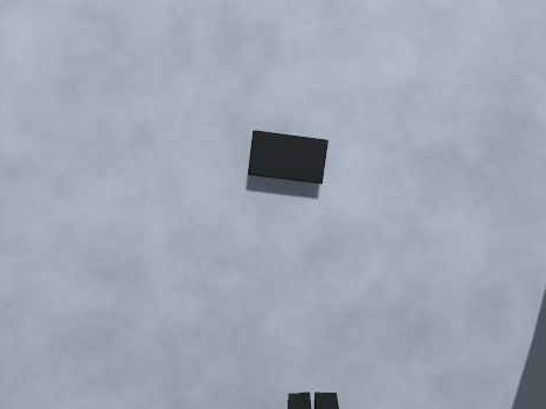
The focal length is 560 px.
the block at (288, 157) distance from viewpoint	36.3 cm.
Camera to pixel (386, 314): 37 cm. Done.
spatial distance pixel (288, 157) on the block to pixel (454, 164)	11.1 cm.
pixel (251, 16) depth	33.7 cm.
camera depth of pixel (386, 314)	37 cm.
